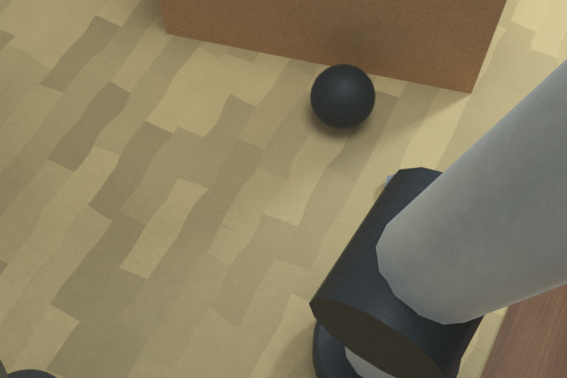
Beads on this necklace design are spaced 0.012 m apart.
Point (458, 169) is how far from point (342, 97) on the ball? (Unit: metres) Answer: 0.33
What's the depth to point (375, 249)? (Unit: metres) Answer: 0.36
